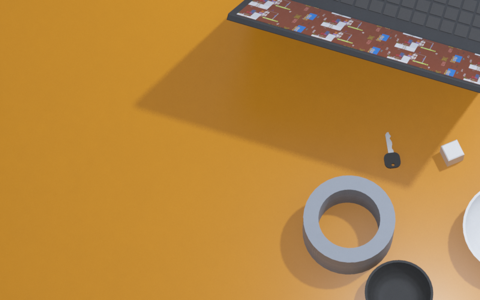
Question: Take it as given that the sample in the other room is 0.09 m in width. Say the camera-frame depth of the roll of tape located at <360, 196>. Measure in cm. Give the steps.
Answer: Physical size: about 11.2 cm
Edges: (303, 219), (394, 230)
Size in the image = sqrt((394 - 303)^2 + (230 - 219)^2) = 92 px
Focal length: about 2200 px
Distance = focal length * physical size / size in the image = 2200 * 11.2 / 92 = 267.8 cm
